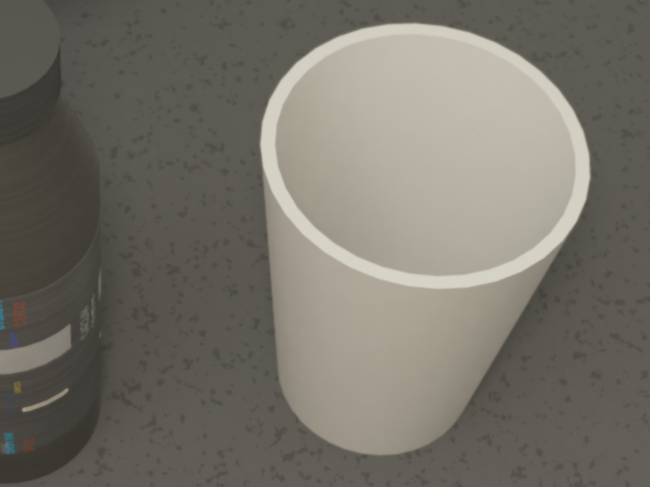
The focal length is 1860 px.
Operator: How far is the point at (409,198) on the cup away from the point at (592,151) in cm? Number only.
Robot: 8.5
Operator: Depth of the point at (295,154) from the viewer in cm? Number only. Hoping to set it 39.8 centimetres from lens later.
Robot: 42.4
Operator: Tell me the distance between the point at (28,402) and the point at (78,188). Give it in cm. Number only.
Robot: 6.6
